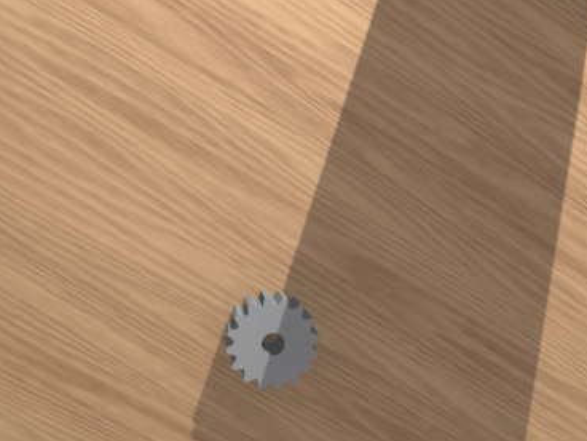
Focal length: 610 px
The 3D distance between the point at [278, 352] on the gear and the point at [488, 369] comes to 9.3 cm.
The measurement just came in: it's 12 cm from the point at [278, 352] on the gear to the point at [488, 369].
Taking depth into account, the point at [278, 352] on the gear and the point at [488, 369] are 12 cm apart.
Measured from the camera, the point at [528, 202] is 33.4 cm away.
